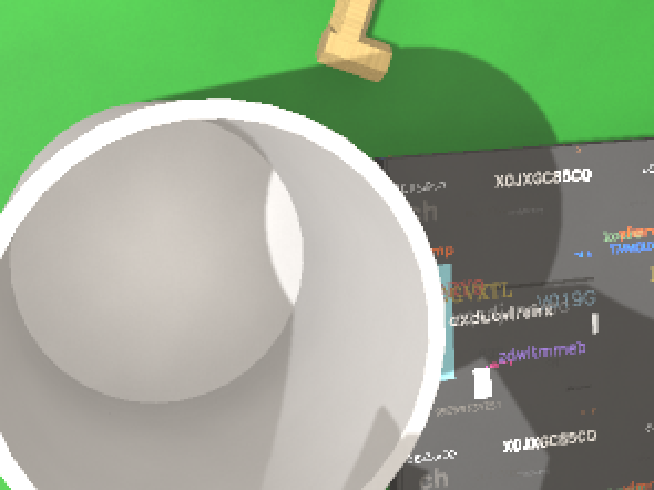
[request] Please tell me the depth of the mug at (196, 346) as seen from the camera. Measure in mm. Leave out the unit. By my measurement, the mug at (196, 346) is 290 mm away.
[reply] 290
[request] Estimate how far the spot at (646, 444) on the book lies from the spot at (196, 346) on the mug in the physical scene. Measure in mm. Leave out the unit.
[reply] 141
